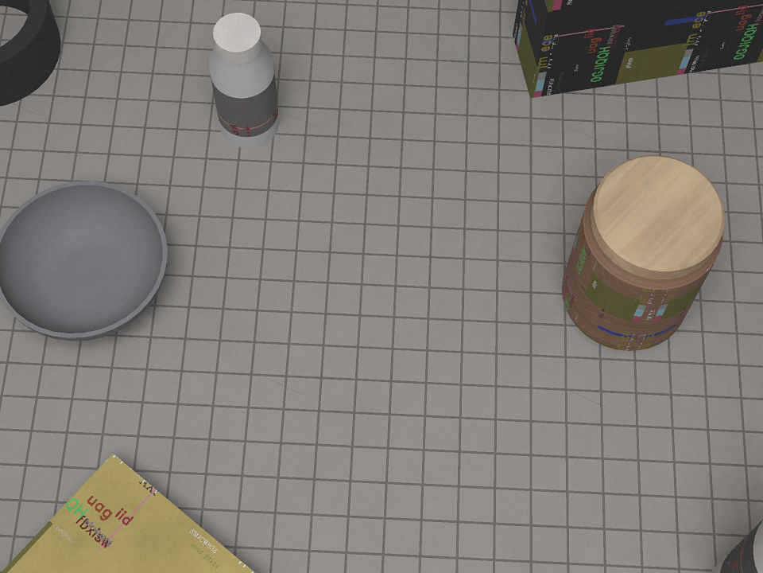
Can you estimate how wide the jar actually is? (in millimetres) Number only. 81
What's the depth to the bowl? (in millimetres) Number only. 905
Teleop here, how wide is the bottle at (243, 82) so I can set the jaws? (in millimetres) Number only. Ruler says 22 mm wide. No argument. 22
